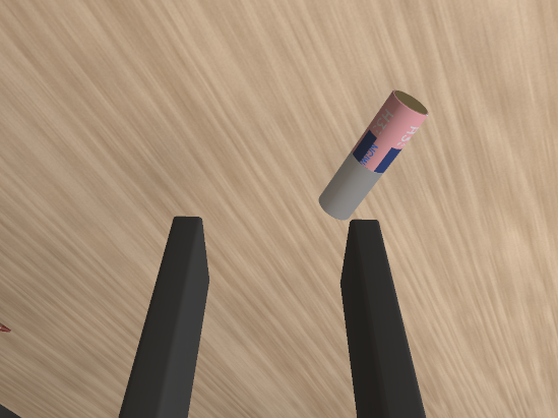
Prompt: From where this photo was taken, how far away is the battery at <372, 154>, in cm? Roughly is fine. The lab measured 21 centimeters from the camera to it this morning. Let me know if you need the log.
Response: 21 centimeters

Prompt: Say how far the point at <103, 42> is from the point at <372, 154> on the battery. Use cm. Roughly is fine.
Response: 13 centimeters

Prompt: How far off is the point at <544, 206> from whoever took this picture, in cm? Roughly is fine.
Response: 25 centimeters

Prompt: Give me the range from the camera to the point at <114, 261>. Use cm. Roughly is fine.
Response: 28 centimeters

